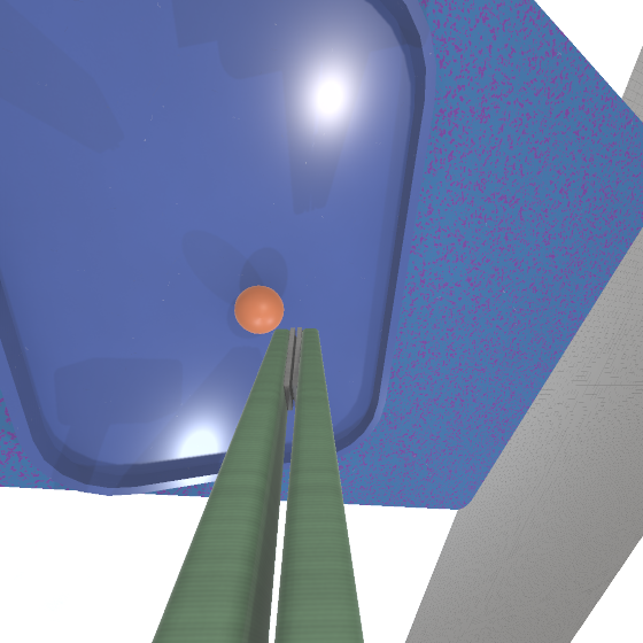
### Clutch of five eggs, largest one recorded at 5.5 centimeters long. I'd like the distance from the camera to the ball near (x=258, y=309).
13.2 centimeters

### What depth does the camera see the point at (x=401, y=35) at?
13.4 centimeters

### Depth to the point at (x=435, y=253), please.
18 centimeters

